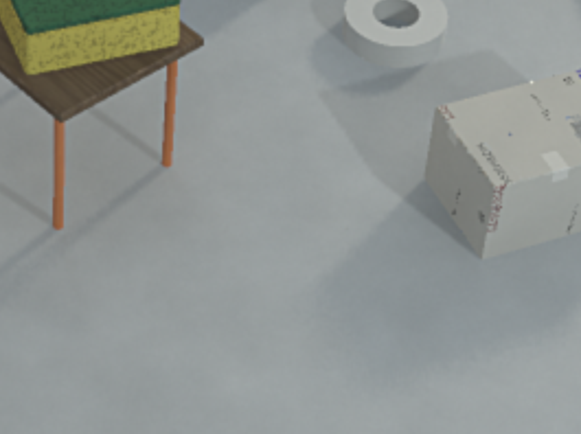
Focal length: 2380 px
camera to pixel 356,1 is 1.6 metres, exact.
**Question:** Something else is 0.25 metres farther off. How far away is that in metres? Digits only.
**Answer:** 1.85

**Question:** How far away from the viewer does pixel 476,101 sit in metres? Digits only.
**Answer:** 1.47

